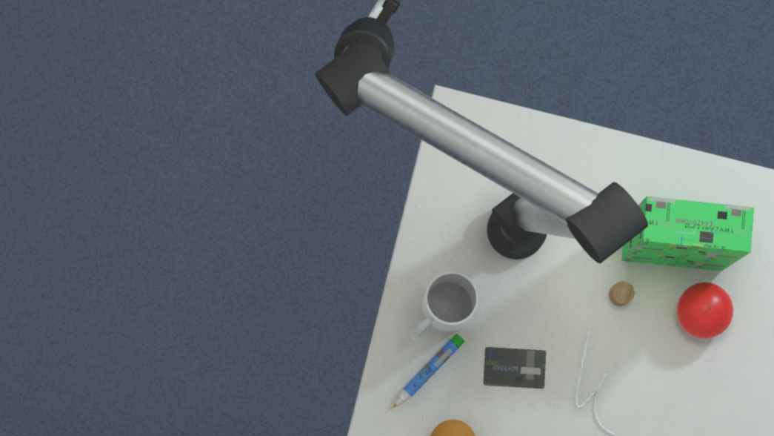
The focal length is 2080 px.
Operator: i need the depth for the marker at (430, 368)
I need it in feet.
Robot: 9 feet
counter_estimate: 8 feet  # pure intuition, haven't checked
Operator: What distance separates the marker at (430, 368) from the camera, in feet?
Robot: 9 feet
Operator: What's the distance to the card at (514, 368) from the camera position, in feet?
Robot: 10 feet
